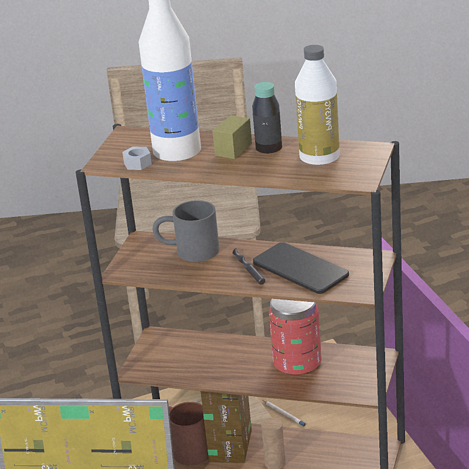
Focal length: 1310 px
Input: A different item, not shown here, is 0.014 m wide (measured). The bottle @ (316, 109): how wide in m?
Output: Approx. 0.06 m
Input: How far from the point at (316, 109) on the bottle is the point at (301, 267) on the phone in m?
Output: Approx. 0.29 m
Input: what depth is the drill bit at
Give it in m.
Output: Approx. 2.11 m
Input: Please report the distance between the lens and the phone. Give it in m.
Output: Approx. 2.12 m
